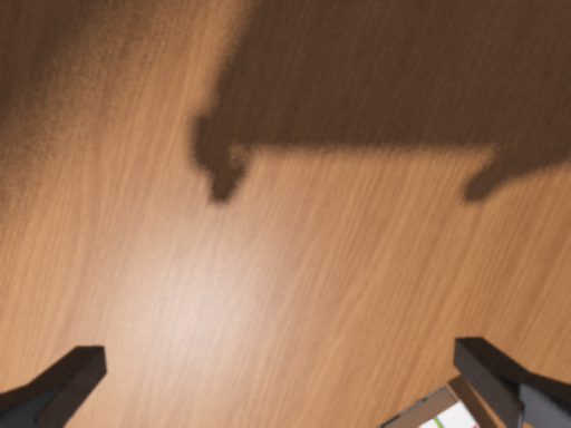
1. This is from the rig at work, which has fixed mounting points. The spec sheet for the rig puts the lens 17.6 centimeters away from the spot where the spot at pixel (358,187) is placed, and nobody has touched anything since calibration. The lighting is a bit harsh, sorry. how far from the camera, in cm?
17.6
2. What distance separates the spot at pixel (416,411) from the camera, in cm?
18.9
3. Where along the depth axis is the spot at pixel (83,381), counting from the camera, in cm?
9
